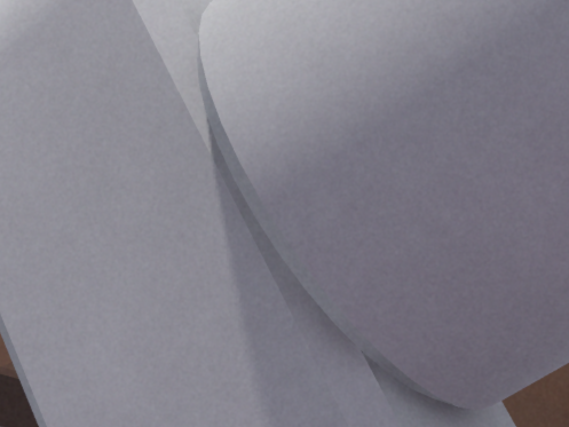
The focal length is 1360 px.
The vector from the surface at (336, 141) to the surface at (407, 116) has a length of 0.009 m.
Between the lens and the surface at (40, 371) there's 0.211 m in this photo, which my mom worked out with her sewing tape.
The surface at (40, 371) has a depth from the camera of 0.211 m.
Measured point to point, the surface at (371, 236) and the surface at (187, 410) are 0.04 m apart.
